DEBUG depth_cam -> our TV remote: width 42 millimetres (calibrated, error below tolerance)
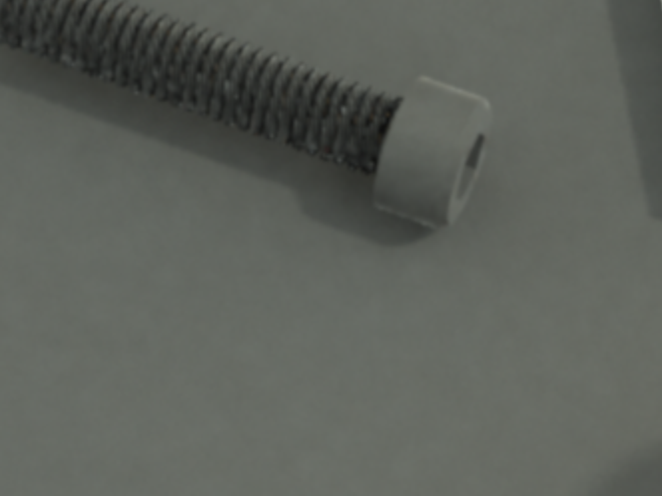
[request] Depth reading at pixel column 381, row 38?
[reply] The distance between the lens and pixel column 381, row 38 is 1022 millimetres.
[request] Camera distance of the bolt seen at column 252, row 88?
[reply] Along the camera's viewing axis, the bolt seen at column 252, row 88 is 989 millimetres out.
